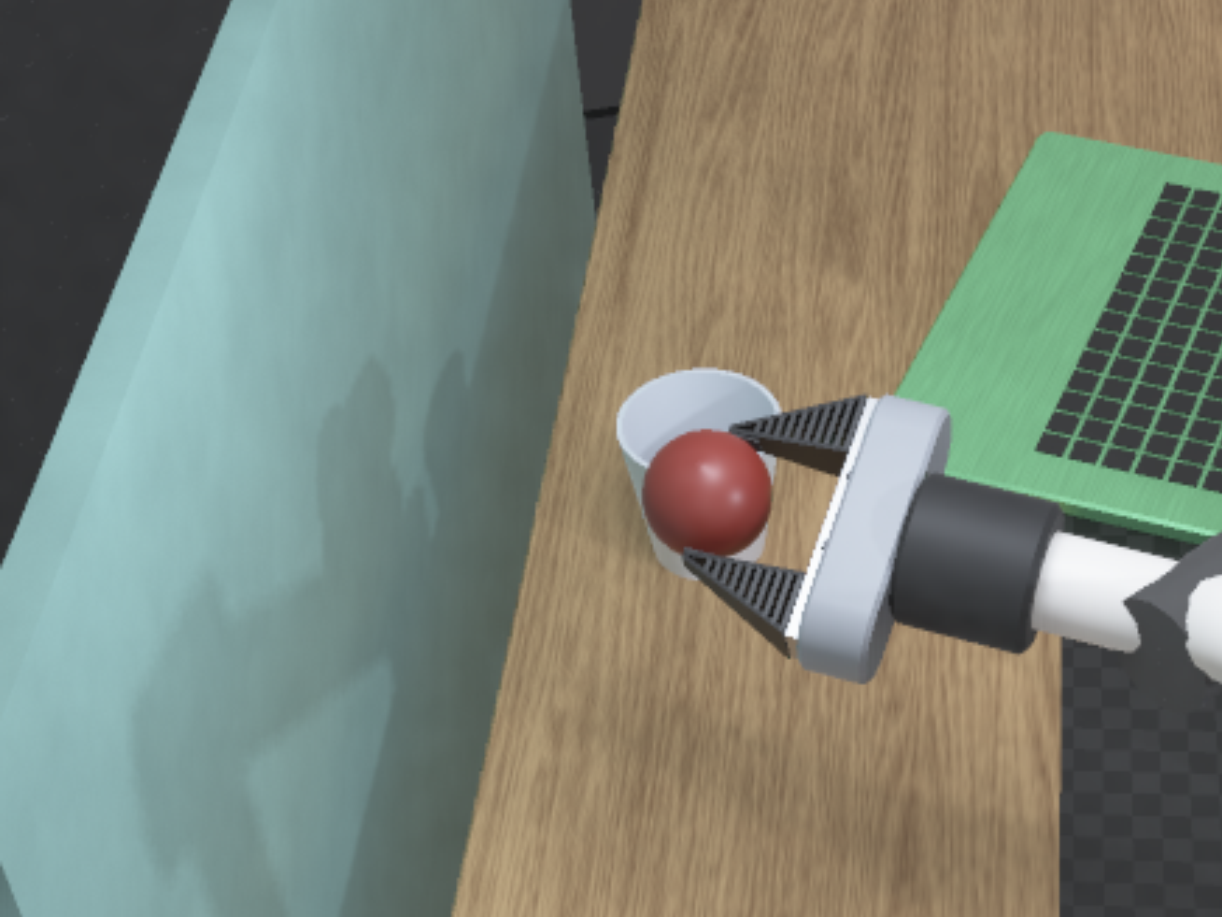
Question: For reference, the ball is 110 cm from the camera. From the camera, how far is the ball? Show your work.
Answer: Distance ≈ 110.0 cm (given)
So the depth is 110.0 cm.
